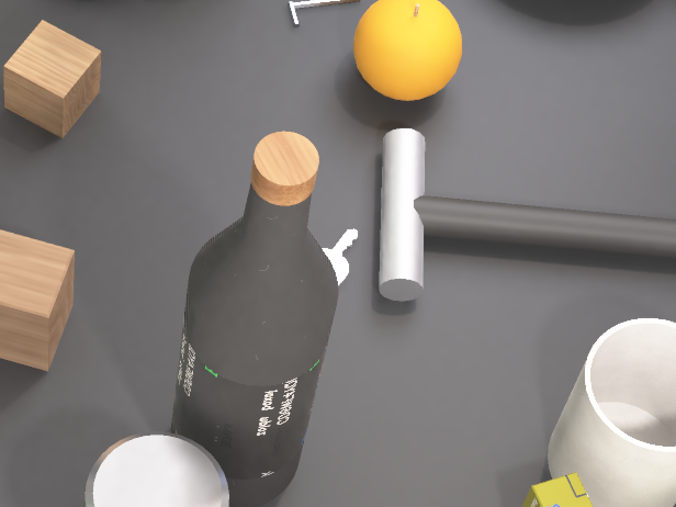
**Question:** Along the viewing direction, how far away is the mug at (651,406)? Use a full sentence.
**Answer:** Seen from the camera, the mug at (651,406) lies at a depth of 49.4 inches.

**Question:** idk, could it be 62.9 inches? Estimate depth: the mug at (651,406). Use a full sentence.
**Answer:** The range from the camera to the mug at (651,406) is 49.4 inches.

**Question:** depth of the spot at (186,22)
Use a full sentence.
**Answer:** The depth of the spot at (186,22) is 54.2 inches.

